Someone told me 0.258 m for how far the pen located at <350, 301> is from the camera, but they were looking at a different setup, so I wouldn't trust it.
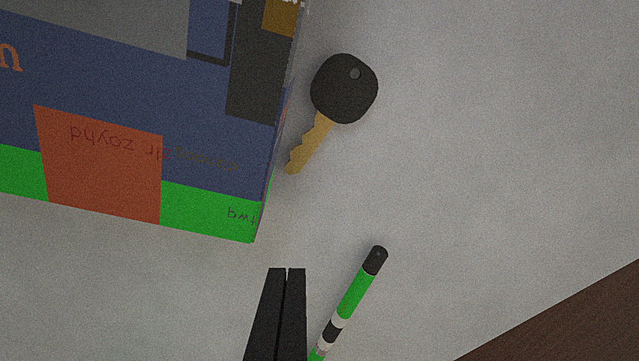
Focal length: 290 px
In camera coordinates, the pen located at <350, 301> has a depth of 0.148 m.
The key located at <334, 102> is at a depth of 0.108 m.
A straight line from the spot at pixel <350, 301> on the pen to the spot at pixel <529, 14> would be 0.141 m long.
